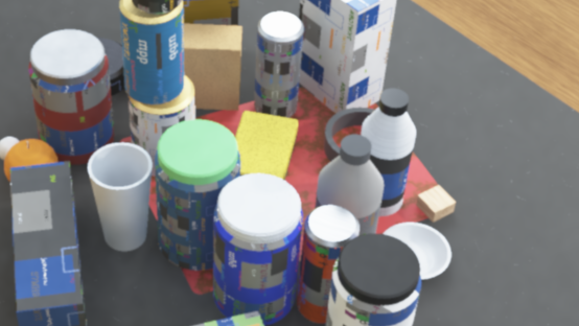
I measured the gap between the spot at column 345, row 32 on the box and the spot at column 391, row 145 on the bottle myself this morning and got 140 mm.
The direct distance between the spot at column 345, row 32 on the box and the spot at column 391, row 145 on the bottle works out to 140 mm.
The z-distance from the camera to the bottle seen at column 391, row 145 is 964 mm.
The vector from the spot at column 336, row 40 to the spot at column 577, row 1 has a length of 1514 mm.
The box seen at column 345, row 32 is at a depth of 1045 mm.
